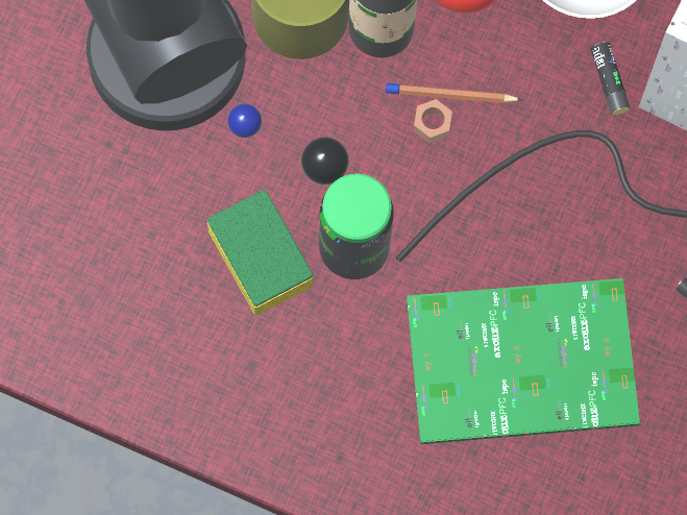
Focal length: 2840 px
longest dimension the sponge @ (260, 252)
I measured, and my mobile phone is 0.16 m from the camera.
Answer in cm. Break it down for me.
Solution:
Distance from the camera ≈ 248.9 cm
Opposite edges: (234, 205), (286, 299)
Apparent size = sqrt((286 - 234)^2 + (299 - 205)^2) = 107 px
Real size = distance from the camera * apparent size / focal length = 248.9 * 107 / 2840 = 9.4 cm
